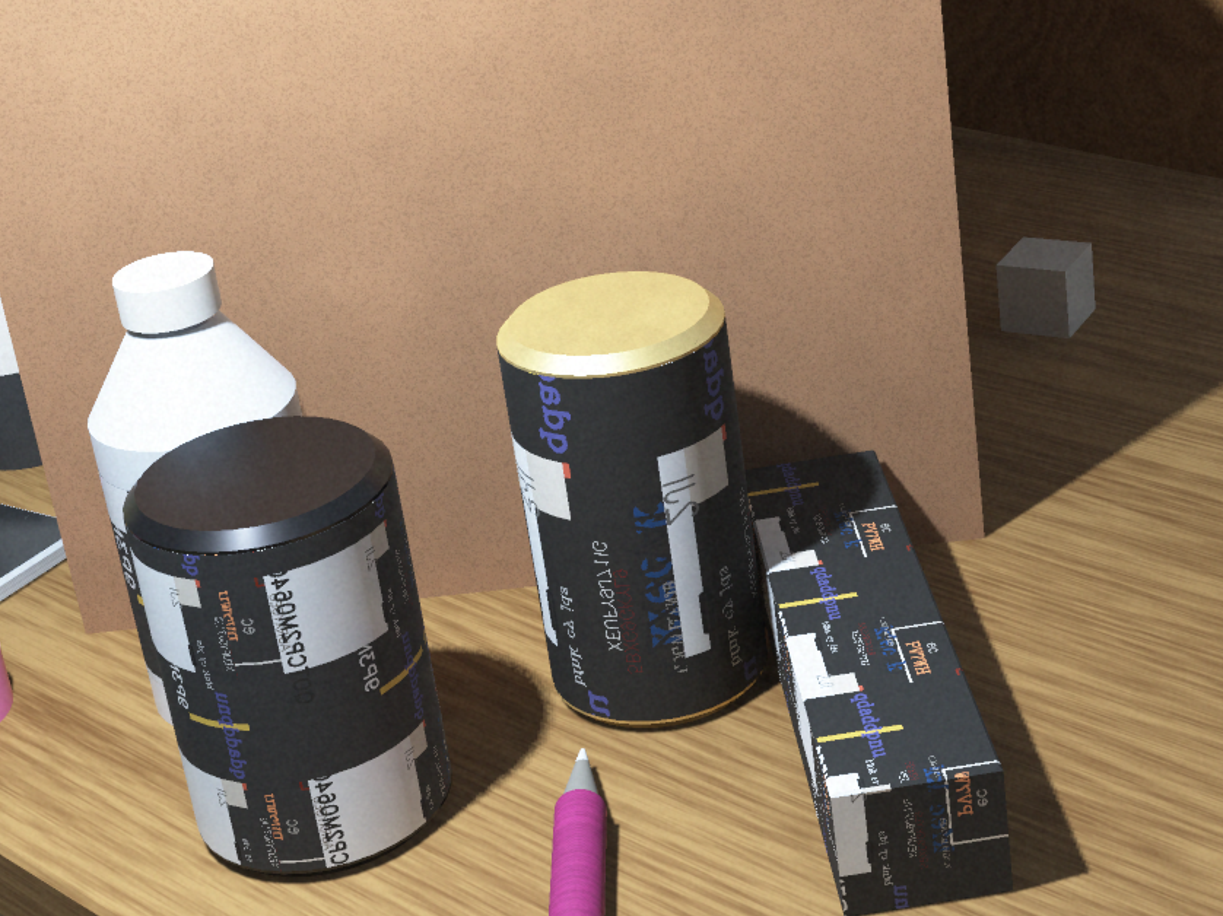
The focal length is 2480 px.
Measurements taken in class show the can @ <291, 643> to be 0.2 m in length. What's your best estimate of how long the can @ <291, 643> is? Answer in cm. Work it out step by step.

Physical size ≈ 20.0 cm, as given
So the length is 20.0 cm.
